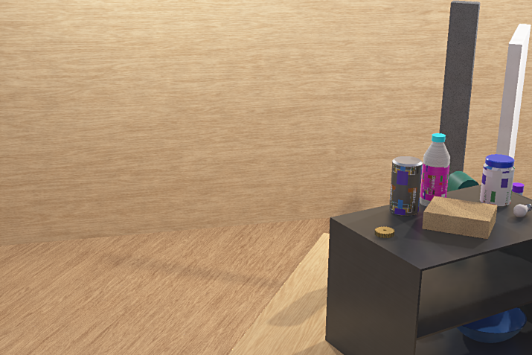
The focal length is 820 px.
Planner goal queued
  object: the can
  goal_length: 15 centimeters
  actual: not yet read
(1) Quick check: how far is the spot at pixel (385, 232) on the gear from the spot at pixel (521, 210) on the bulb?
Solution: I get 33 centimeters.
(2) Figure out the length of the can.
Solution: 13 centimeters or so.
